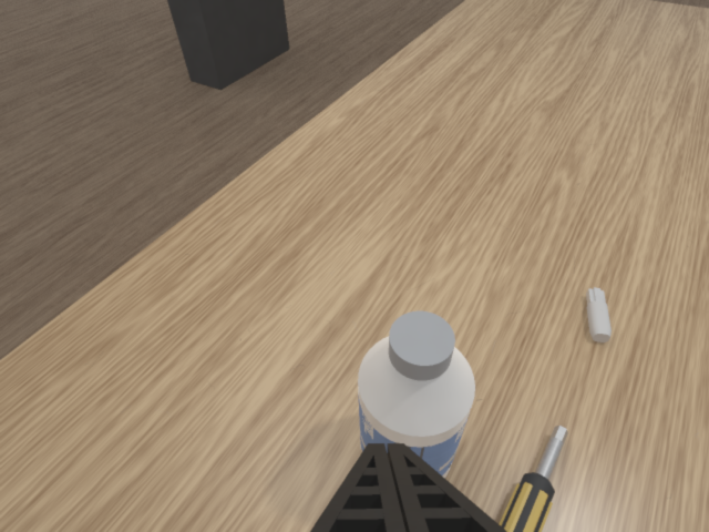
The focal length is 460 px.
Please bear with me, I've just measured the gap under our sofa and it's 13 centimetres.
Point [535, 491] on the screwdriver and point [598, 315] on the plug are 15 centimetres apart.
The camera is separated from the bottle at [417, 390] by 21 centimetres.
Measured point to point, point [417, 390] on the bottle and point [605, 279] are 27 centimetres apart.
